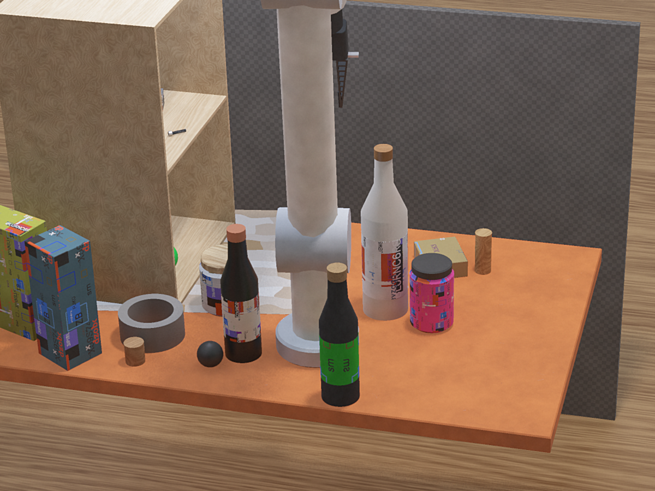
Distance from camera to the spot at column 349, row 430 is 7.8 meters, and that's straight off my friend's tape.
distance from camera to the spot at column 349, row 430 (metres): 7.8
